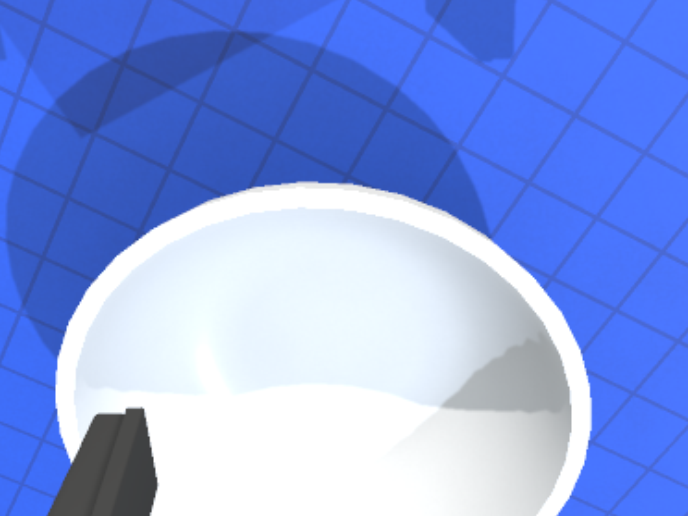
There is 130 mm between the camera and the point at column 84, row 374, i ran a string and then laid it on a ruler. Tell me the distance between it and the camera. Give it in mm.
130 mm

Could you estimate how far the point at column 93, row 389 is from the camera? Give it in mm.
134 mm

